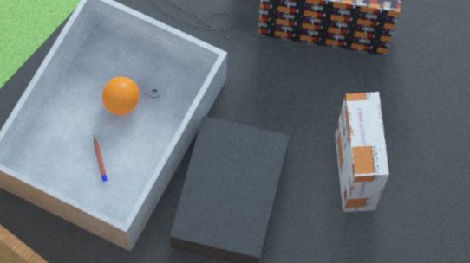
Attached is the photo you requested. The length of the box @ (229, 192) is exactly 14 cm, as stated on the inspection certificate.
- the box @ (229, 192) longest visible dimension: 14 cm
